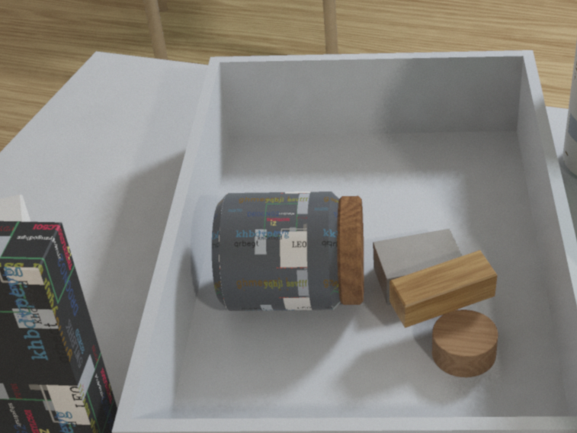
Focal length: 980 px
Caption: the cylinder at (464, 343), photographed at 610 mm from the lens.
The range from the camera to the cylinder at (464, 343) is 610 mm.
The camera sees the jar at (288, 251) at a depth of 622 mm.
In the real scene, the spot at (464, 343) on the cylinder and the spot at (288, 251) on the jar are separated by 126 mm, point to point.
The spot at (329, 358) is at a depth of 637 mm.
